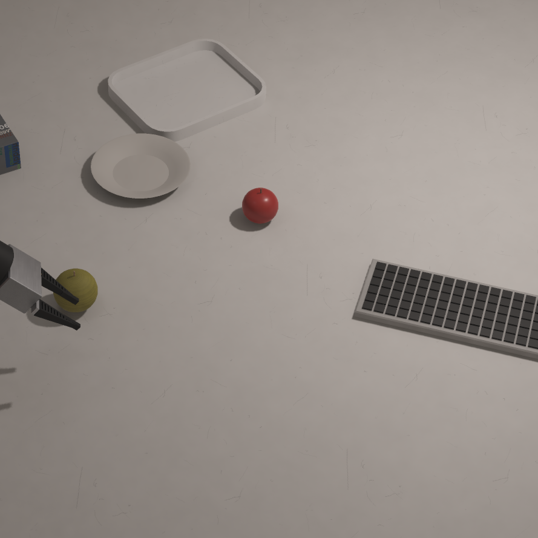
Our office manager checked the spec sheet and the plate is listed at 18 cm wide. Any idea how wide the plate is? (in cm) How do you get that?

Actual size ≈ 18.0 cm (as stated)
Answer: 18.0 cm
